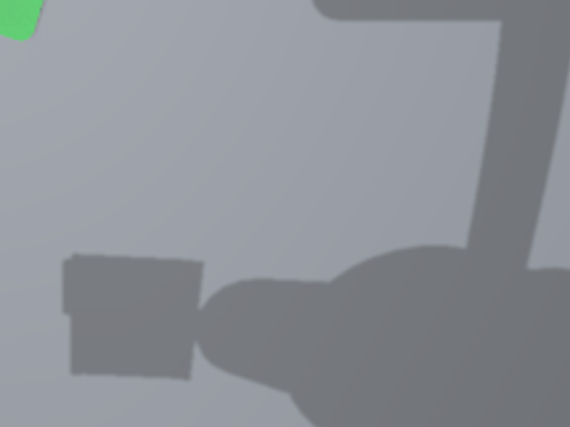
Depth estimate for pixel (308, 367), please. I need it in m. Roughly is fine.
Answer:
0.22m
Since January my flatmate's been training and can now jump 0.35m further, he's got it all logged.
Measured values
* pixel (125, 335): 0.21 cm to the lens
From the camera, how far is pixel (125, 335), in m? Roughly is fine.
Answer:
It looks closer to 0.21m, so I'd double-check that 0.21 cm.
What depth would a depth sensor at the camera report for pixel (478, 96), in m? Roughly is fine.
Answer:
0.19m
